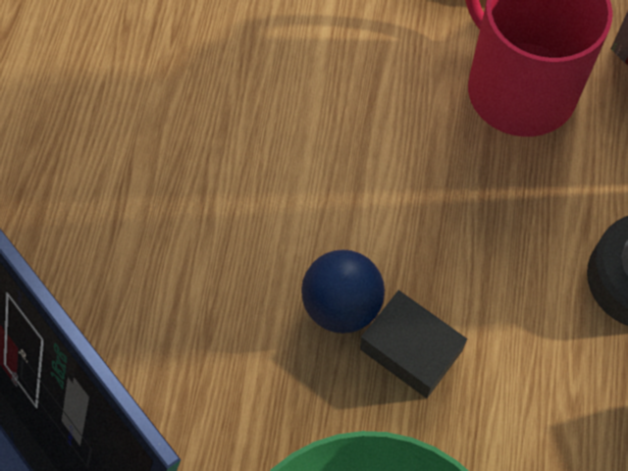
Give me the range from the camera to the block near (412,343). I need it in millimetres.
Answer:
650
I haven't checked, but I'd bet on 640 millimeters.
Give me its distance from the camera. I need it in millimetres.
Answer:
650
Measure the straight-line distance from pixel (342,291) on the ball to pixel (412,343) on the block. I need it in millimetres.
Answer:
59
